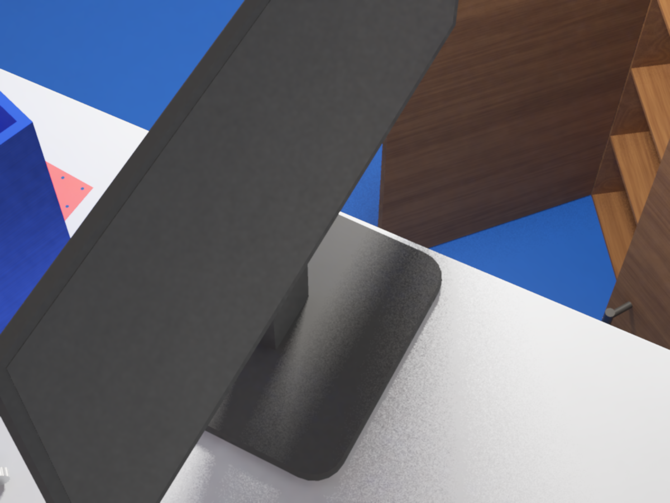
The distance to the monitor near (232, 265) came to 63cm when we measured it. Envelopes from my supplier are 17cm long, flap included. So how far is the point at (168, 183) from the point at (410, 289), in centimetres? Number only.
33

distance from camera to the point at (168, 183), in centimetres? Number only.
51

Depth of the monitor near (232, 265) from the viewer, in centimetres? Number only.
63

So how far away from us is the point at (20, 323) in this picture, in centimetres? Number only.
45

